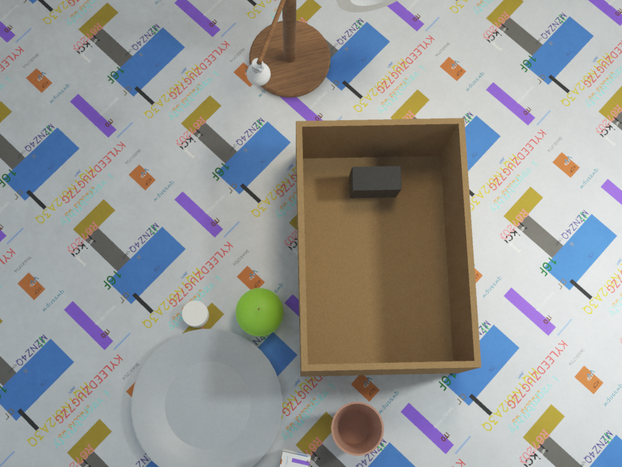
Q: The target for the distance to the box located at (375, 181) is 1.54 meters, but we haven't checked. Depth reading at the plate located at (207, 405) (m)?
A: 1.39 meters
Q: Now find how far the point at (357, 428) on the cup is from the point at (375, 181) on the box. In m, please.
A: 0.4 meters
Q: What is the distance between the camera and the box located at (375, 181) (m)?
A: 1.39 meters
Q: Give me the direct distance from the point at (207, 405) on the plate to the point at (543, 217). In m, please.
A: 0.65 meters
